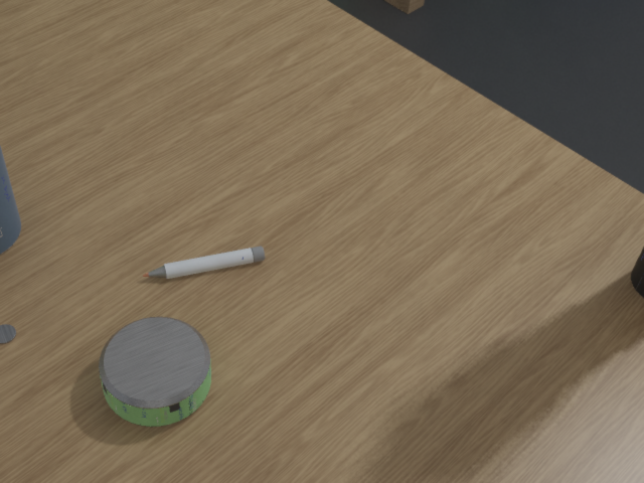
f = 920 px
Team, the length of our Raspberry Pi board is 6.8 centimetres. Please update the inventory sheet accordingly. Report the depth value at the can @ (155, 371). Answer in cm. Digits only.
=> 69.5
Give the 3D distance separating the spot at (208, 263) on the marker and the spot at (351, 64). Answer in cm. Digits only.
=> 33.6
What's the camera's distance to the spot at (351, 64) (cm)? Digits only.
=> 102.1
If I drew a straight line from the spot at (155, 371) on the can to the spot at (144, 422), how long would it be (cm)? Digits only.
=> 3.9
